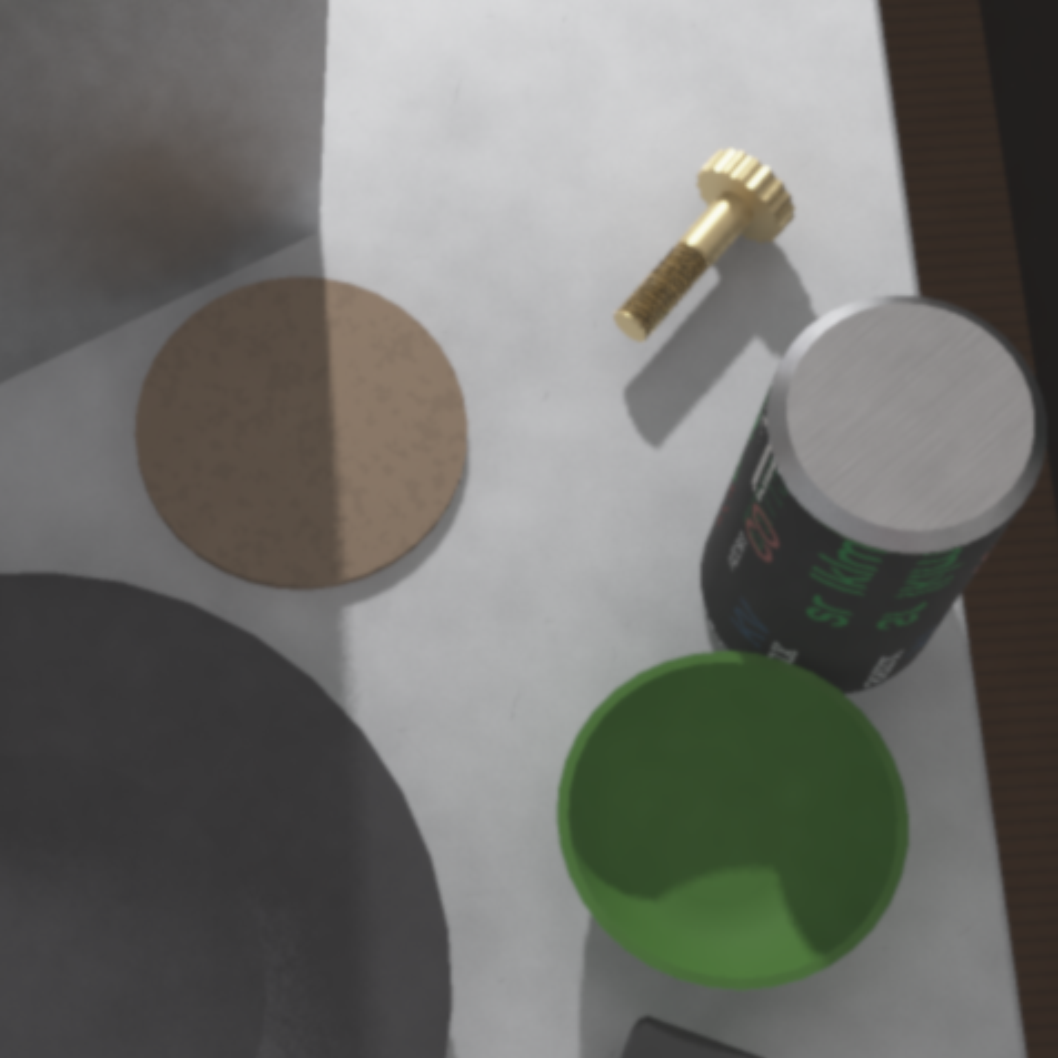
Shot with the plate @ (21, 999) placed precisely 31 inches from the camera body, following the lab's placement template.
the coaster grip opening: 4 inches
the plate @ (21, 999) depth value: 31 inches
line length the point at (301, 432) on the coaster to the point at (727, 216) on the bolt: 5 inches
